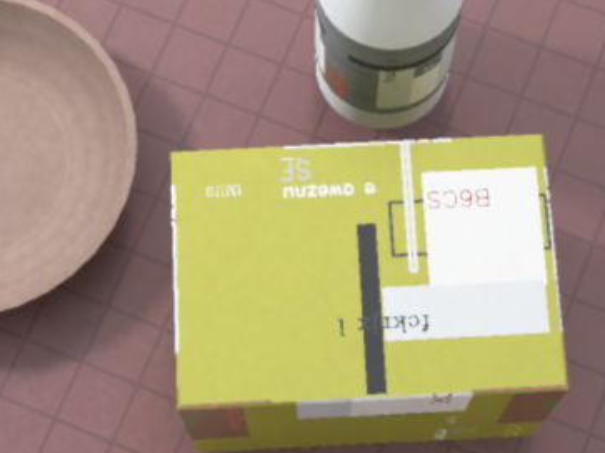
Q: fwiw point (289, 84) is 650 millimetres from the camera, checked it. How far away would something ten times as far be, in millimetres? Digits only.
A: 6500
